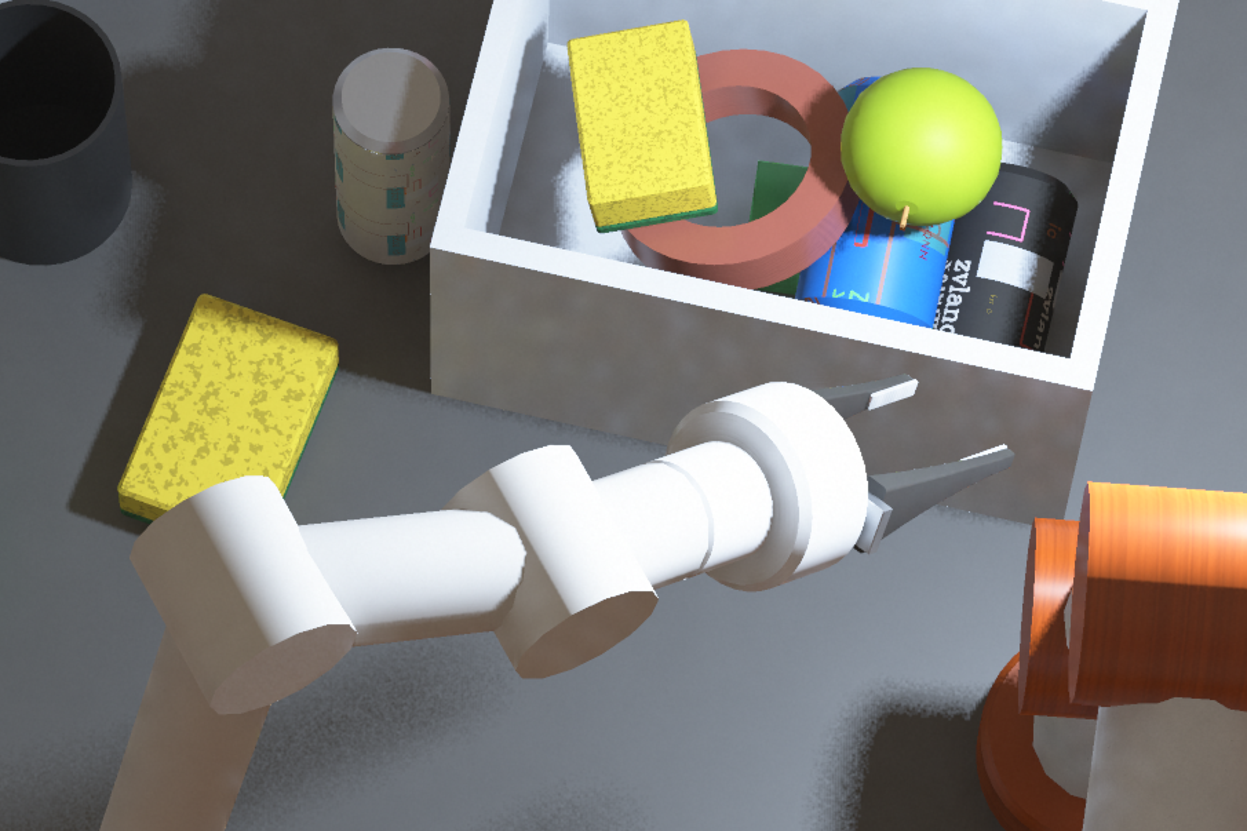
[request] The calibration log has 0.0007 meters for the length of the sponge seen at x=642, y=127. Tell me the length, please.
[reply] That 0.0007 meters doesn't fit this picture. I'd estimate 0.09 meters.
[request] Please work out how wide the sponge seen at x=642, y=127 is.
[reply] 0.06 meters or so.
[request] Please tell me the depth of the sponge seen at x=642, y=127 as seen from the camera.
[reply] 3.12 meters or so.
